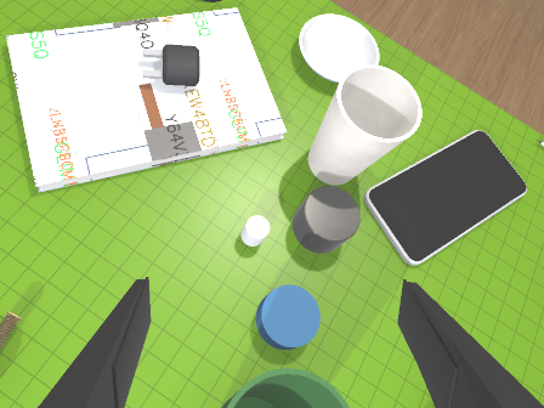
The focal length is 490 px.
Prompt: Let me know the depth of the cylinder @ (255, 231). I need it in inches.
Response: It's about 15.1 inches away.

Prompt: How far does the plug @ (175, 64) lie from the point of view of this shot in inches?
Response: 15.8 inches.

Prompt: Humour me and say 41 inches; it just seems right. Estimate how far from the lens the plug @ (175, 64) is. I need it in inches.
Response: 15.8 inches from the camera.

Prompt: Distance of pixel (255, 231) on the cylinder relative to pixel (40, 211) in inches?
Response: The distance is about 6.6 inches.

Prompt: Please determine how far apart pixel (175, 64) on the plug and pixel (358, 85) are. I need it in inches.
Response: It comes to 6 inches.

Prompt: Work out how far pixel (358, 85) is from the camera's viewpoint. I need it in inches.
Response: The depth is 15.1 inches.

